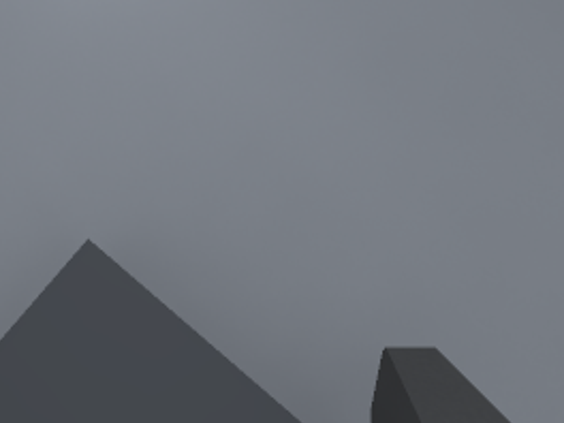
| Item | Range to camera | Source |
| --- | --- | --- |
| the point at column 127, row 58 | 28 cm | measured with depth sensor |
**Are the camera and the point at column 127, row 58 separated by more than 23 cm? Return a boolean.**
true

